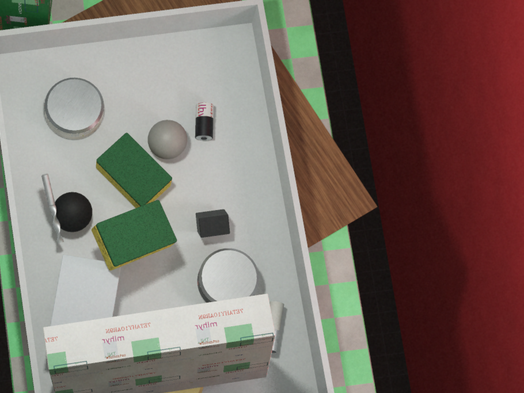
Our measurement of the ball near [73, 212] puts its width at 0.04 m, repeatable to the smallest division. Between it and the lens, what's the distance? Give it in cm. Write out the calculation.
Physical size ≈ 4.0 cm (given)
Opposite edges: (57, 217), (90, 205)
Apparent size = √((90 - 57)² + (217 - 205)²) = 35 px
Focal length ≈ 1650 px
Depth = focal length × physical size / apparent size = 1650 × 4.0 / 35 = 188.6 cm
